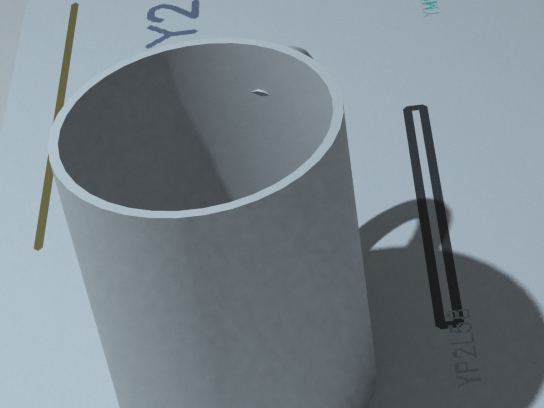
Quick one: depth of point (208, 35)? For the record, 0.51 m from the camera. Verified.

0.51 m

